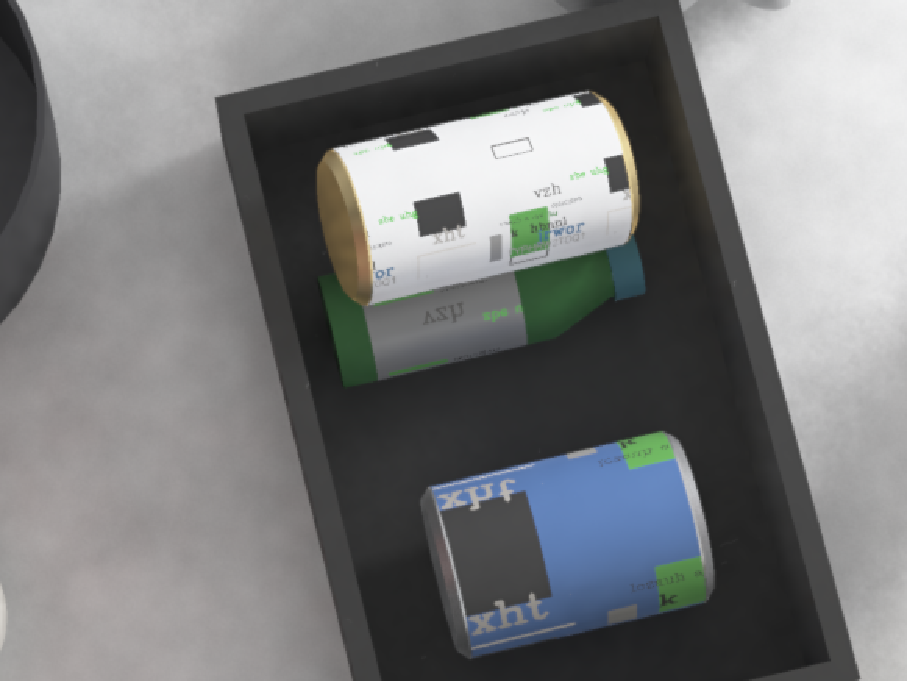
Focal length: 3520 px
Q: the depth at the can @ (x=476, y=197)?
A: around 4.7 feet
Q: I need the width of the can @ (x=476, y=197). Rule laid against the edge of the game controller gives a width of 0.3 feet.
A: around 0.2 feet
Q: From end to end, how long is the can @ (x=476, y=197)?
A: around 0.4 feet
